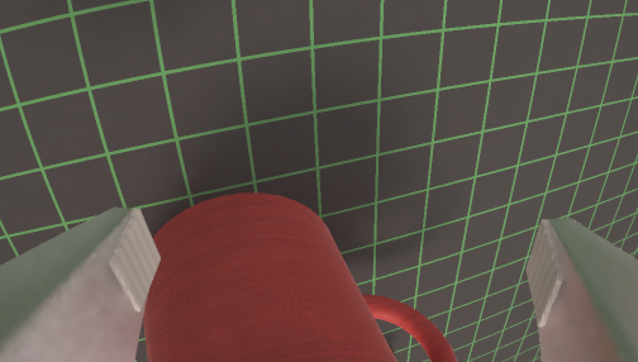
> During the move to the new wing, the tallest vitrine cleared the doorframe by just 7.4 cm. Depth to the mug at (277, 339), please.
13 cm.
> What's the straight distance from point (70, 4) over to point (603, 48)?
20.4 cm.
